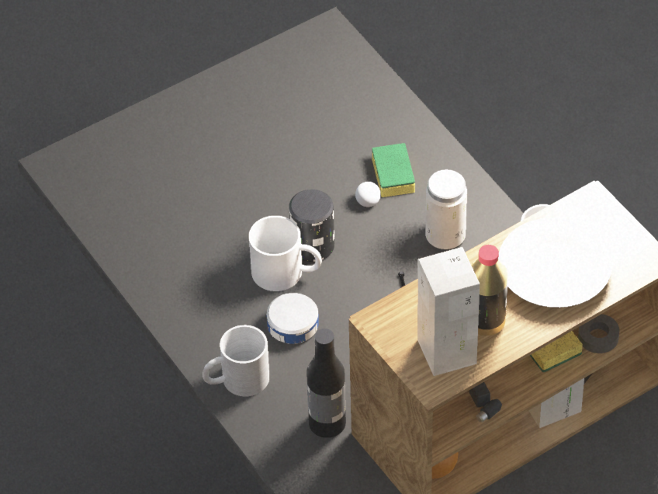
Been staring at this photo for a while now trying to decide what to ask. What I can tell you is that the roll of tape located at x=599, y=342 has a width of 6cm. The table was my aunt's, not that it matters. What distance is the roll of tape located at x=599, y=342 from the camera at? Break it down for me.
Actual size = 6.0 cm (from the question)
Edges: (583, 345), (618, 325)
Apparent size = √((618 - 583)² + (345 - 325)²) = 40 px
Focal length ≈ 2720 px
Distance from the camera = focal length · actual size / apparent size = 2720 · 6.0 / 40 = 408.0 cm
